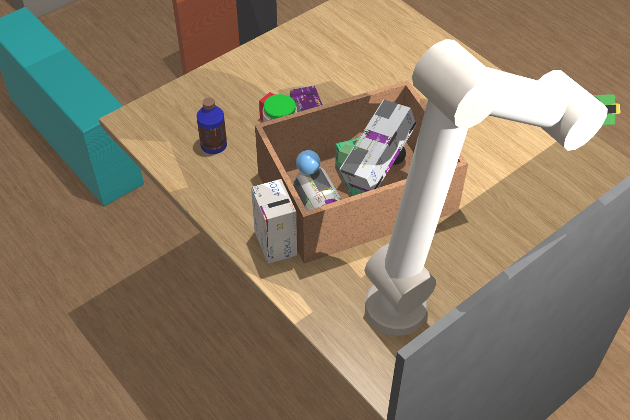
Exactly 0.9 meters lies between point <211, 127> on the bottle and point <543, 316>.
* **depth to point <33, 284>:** 3.04 meters
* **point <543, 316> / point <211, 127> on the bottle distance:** 0.9 meters
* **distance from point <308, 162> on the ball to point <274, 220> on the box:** 0.19 meters
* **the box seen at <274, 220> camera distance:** 1.88 meters
